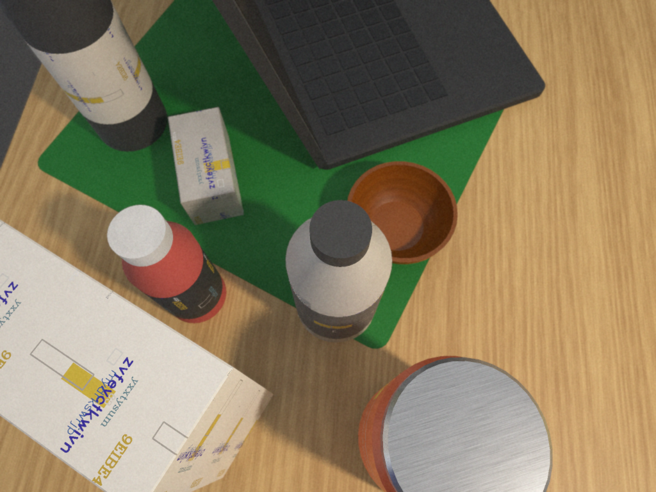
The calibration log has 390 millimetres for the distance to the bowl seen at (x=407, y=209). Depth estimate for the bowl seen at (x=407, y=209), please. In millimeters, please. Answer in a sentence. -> It's 390 millimetres away.
